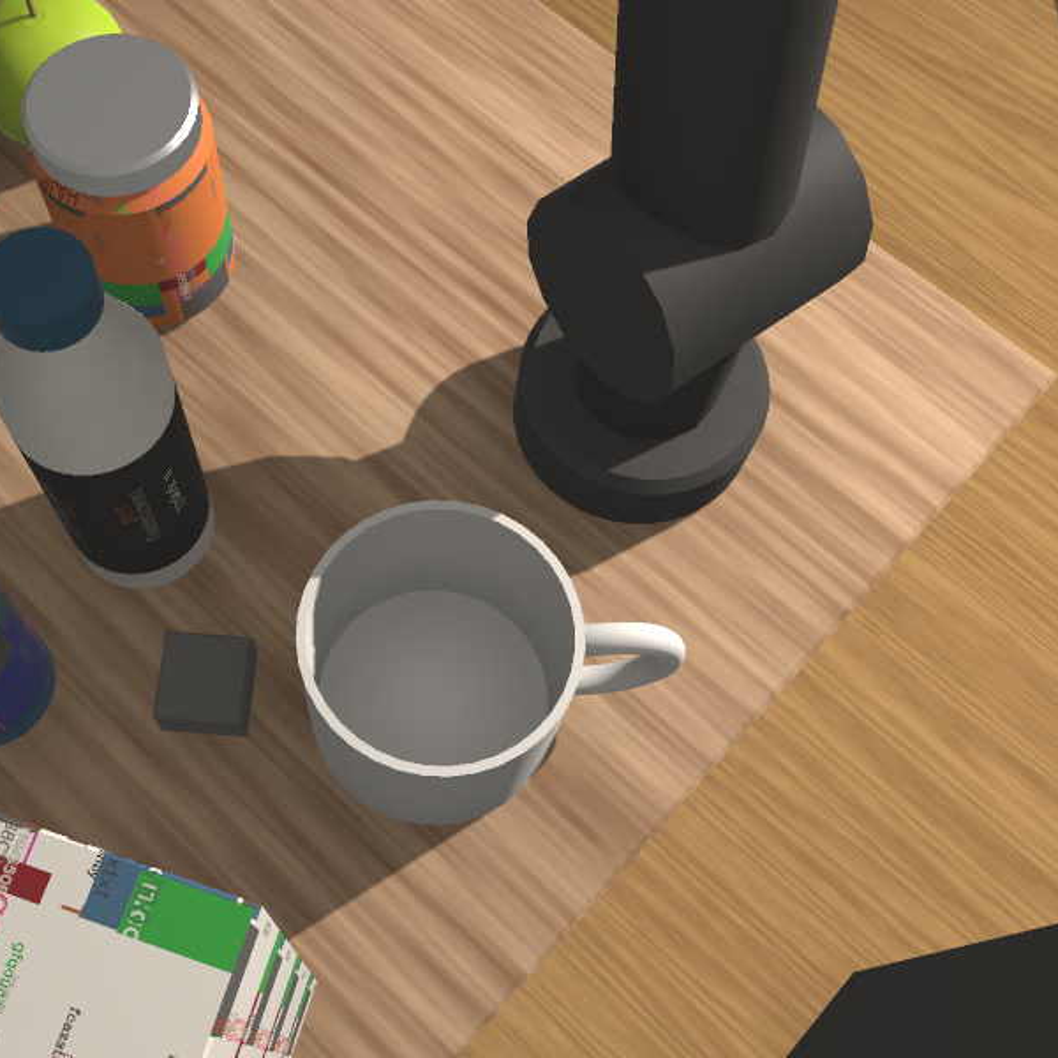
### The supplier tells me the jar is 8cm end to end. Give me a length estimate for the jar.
8cm

